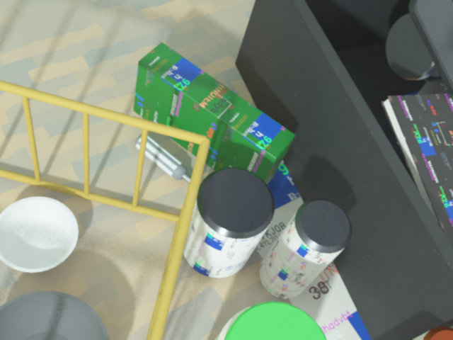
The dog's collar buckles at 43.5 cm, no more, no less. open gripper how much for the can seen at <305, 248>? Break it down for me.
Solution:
Distance ~ 51.9 cm
Endpoints: (281, 233), (327, 265)
Apparent size = sqrt((327 - 281)**2 + (265 - 233)**2) = 56 px
Focal length ~ 570 px
Physical size = distance * apparent size / focal length = 51.9 * 56 / 570 = 5.1 cm
